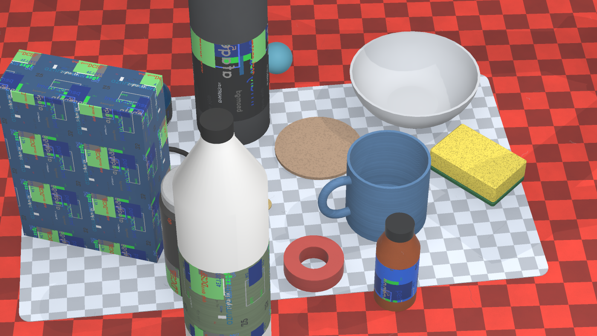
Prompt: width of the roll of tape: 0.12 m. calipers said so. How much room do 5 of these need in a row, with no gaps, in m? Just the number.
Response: 0.6

